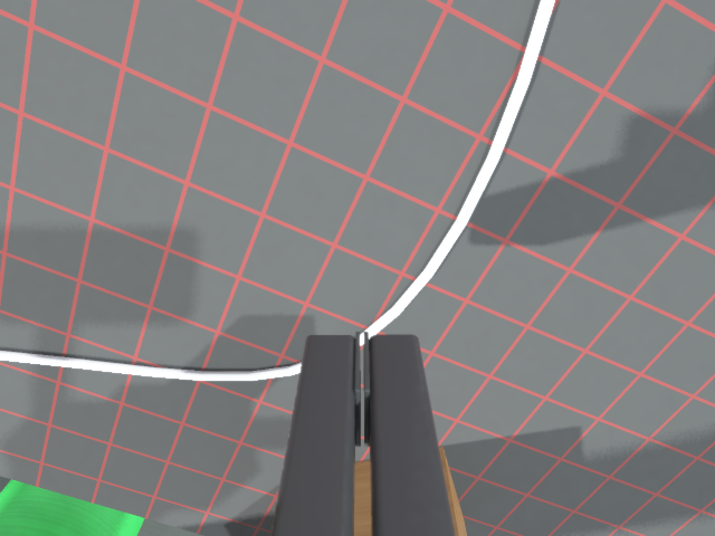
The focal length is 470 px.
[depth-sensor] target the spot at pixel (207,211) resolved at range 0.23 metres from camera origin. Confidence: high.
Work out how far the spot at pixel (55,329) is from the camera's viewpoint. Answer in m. 0.264 metres
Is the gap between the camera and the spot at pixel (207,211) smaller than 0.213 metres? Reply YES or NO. NO
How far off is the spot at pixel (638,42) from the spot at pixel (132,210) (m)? 0.24 metres
